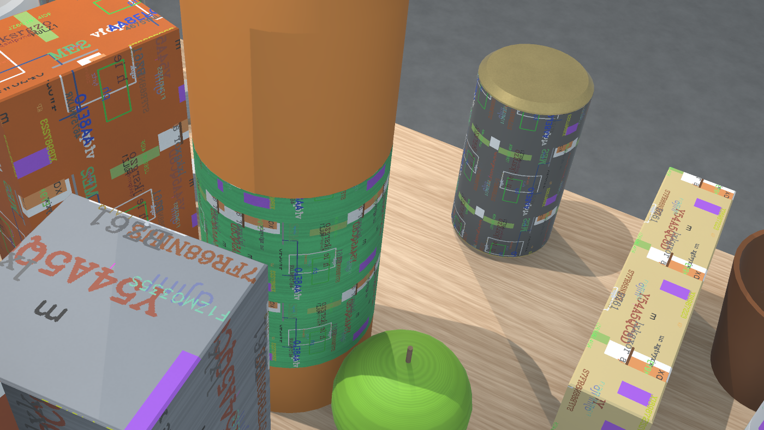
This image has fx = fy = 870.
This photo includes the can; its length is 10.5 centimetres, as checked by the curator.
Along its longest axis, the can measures 10.5 centimetres.
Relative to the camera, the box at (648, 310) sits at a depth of 32.3 centimetres.
